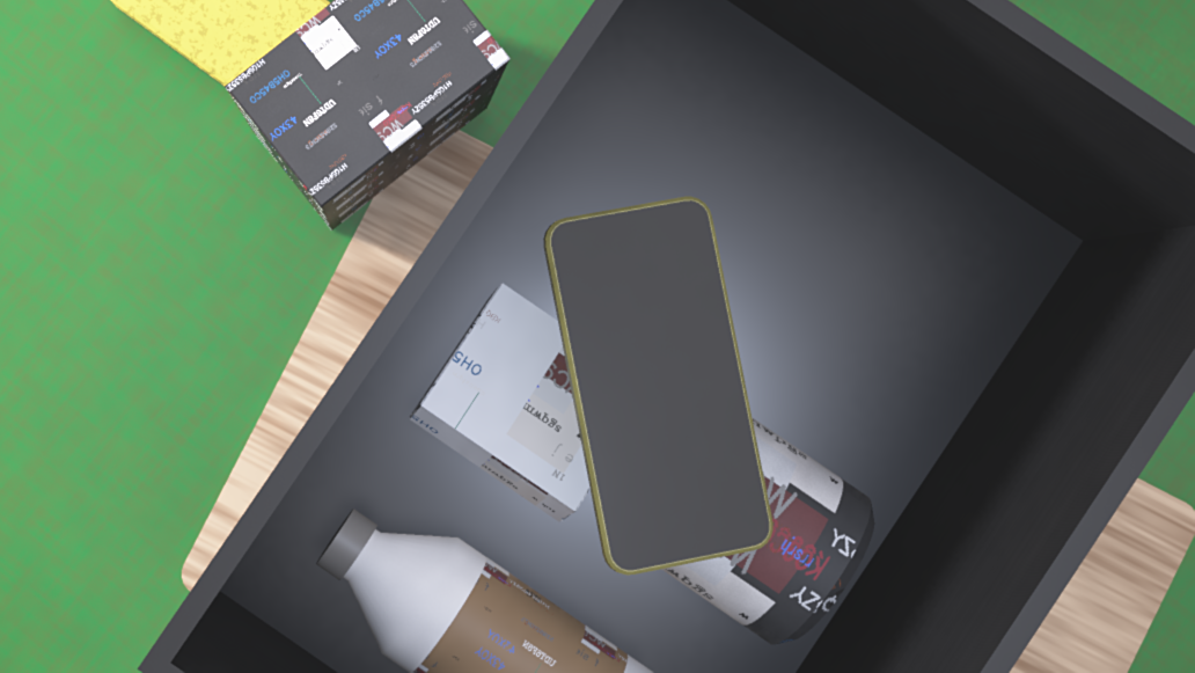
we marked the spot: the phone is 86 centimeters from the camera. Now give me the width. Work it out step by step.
Distance ≈ 86.0 cm, as given
Opposite edges: (573, 401), (741, 368)
Size in pixels = √((741 − 573)² + (401 − 368)²) = 171 px
Focal length ≈ 2070 px
Real size = distance × size in pixels ÷ focal length = 86.0 × 171 ÷ 2070 = 7.1 cm
